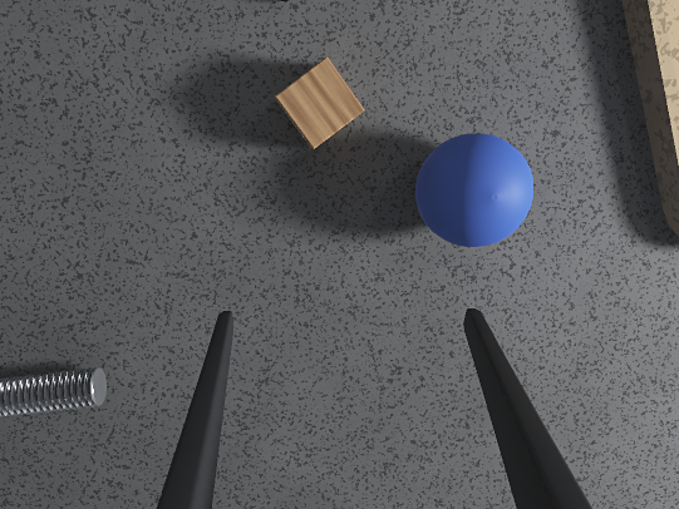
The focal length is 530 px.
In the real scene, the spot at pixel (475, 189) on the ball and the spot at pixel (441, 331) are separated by 79 millimetres, point to point.
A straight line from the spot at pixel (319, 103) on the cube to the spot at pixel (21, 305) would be 148 millimetres long.
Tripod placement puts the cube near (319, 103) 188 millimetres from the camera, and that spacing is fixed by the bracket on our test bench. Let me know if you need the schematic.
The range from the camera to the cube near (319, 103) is 188 millimetres.
